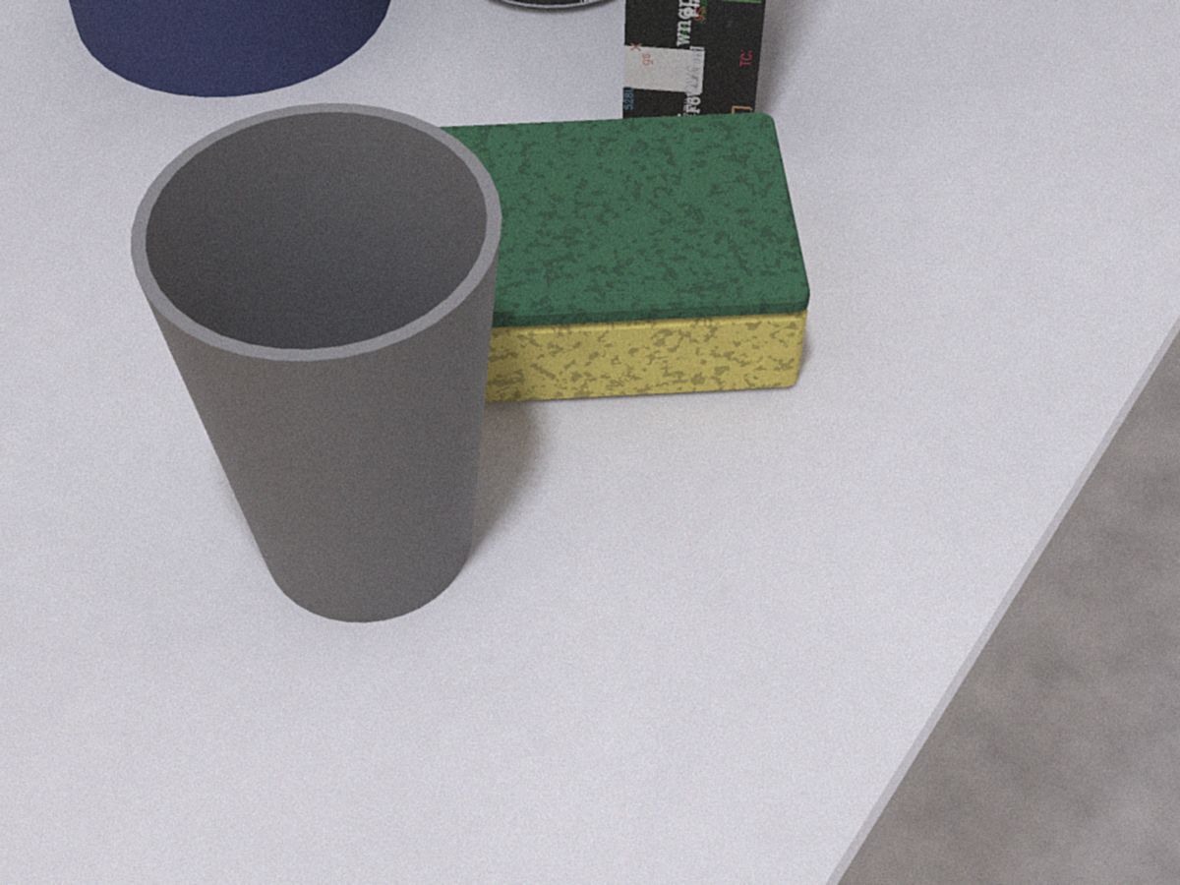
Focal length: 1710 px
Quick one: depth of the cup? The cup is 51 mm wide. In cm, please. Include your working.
Physical size ≈ 5.1 cm (your figure)
Edge pixels: (201, 421), (494, 289)
Size in pixels = √((494 − 201)² + (421 − 289)²) = 321 px
Depth = focal length × physical size / size in pixels = 1710 × 5.1 / 321 = 27.2 cm
